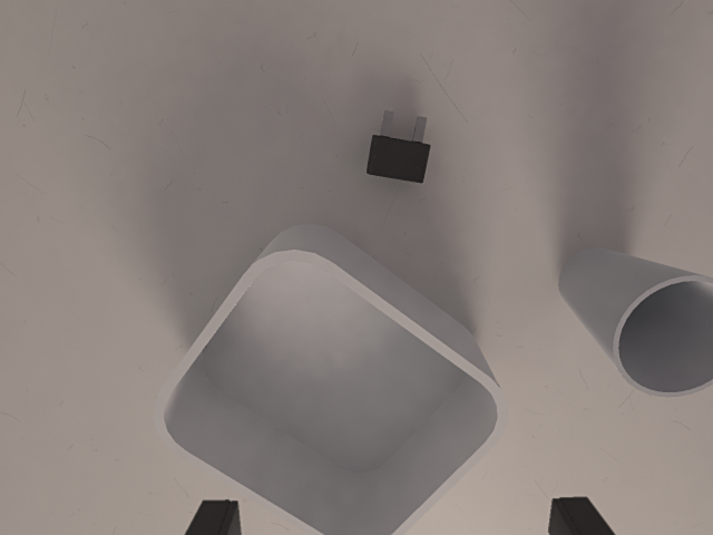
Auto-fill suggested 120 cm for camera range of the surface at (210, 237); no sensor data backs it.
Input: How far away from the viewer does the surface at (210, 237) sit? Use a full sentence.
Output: The depth at the surface at (210, 237) is 33.9 cm.
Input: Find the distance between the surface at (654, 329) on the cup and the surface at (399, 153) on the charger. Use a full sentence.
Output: From the surface at (654, 329) on the cup to the surface at (399, 153) on the charger it is 20.5 cm.
